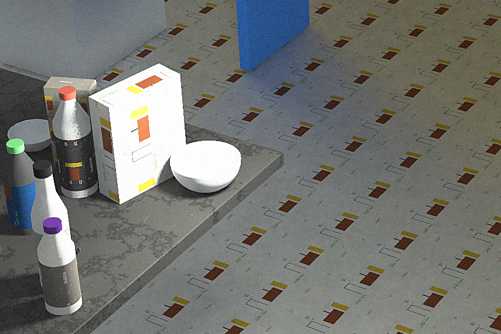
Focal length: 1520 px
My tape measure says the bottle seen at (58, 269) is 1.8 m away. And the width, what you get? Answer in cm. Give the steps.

Depth = 180.0 cm (given)
Edges: (40, 268), (76, 263)
Apparent size = √((76 − 40)² + (268 − 263)²) = 36 px
Actual size = depth × apparent size ÷ focal length = 180.0 × 36 ÷ 1520 = 4.3 cm
